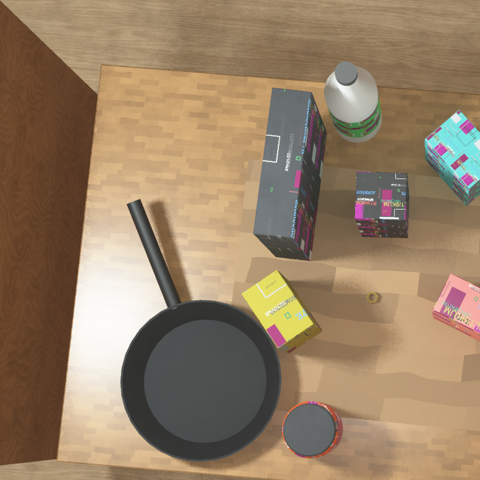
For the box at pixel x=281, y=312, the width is 0.07 m.
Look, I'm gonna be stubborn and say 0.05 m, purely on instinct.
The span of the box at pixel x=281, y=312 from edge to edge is 0.07 m.
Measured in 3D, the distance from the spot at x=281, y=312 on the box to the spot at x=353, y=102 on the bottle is 0.31 m.
